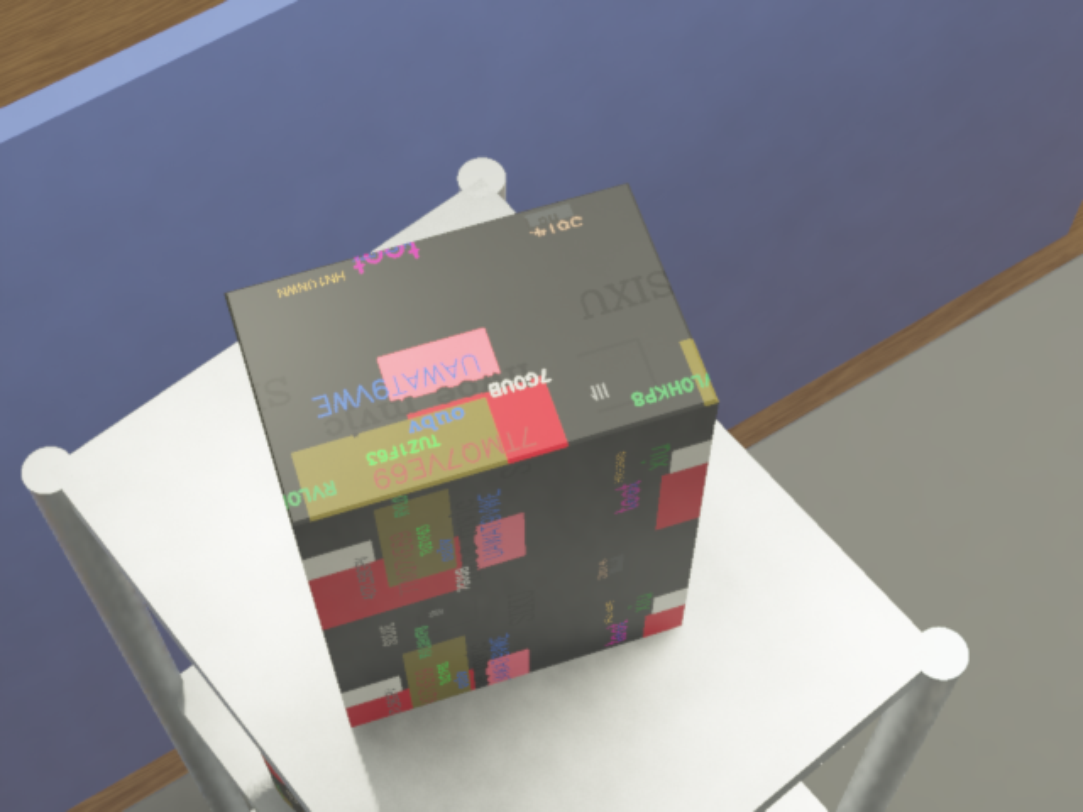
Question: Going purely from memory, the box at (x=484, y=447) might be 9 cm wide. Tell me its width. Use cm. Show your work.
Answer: Distance ≈ 45.4 cm
Edges: (286, 510), (710, 388)
Size in pixels = √((710 − 286)² + (510 − 388)²) = 441 px
Focal length ≈ 1930 px
True size = distance × size in pixels / focal length = 45.4 × 441 / 1930 = 10.4 cm
